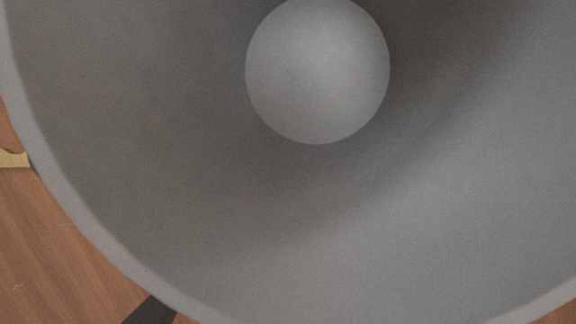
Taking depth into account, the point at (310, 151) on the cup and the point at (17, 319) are 18 cm apart.
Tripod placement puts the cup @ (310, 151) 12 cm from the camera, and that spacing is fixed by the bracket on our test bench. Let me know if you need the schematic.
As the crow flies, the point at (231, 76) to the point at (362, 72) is 5 cm.
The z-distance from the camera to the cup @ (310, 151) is 12 cm.
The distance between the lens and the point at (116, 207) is 4 cm.
